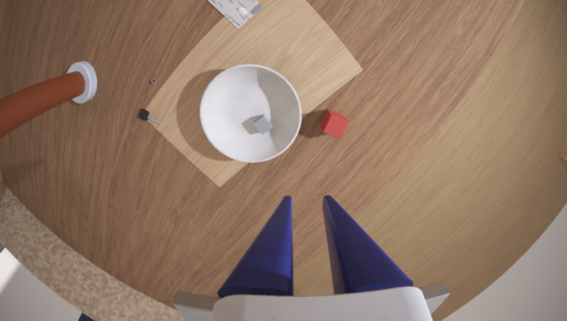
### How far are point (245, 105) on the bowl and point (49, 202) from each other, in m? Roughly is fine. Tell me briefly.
Estimated: 0.8 metres.

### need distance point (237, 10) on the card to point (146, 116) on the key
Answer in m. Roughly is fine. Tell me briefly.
Estimated: 0.26 metres.

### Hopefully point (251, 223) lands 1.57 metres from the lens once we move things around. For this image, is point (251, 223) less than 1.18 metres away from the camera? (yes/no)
Yes.

